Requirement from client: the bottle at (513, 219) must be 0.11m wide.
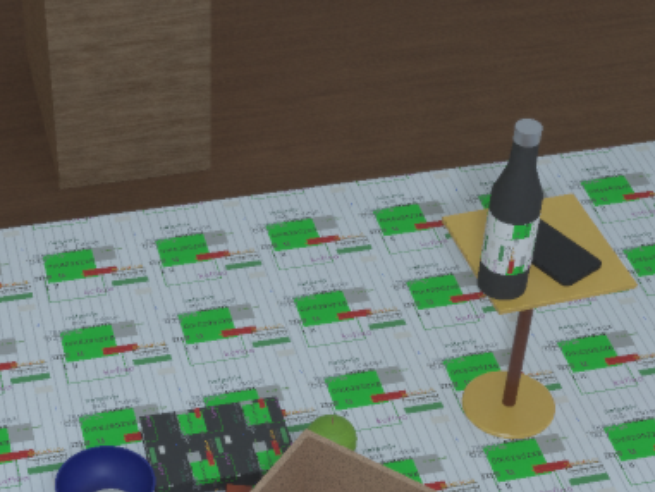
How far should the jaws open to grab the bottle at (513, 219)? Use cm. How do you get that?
Depth: about 182.9 cm
Edges: (488, 204), (539, 214)
Size in pixels = sqrt((539 - 488)^2 + (214 - 204)^2) = 52 px
Focal length: about 1590 px
Real size = depth * size in pixels / focal length = 182.9 * 52 / 1590 = 6.0 cm
